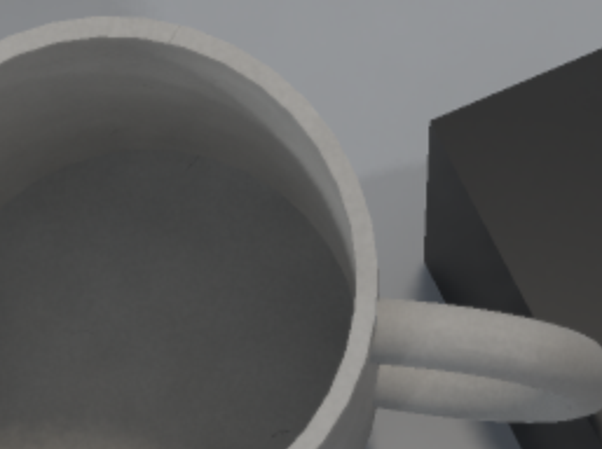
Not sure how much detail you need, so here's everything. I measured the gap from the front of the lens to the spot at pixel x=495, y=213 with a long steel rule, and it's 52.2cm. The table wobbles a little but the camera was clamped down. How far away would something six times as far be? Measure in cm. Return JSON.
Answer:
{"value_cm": 313.2}
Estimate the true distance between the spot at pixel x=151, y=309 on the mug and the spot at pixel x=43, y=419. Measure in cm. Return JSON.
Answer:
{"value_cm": 1.9}
